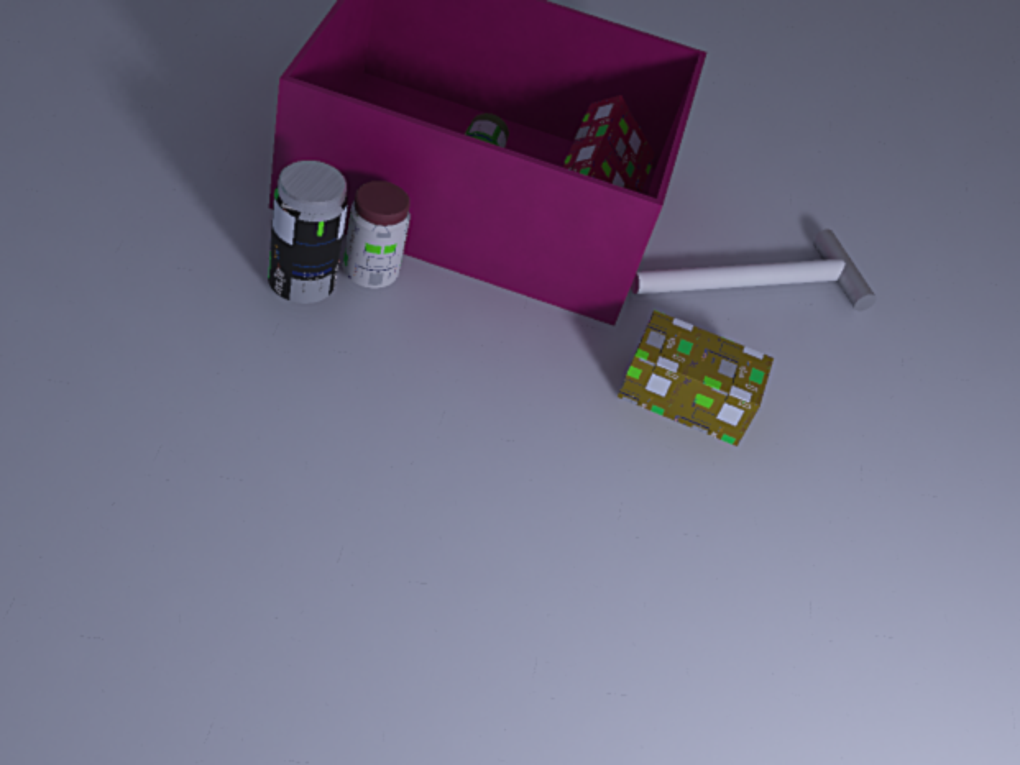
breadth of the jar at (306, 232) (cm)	7
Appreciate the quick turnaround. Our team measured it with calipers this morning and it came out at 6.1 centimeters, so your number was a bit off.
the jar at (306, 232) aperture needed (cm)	6.1
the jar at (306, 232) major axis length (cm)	12.7
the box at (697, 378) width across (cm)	11.1
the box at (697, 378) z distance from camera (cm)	102.4
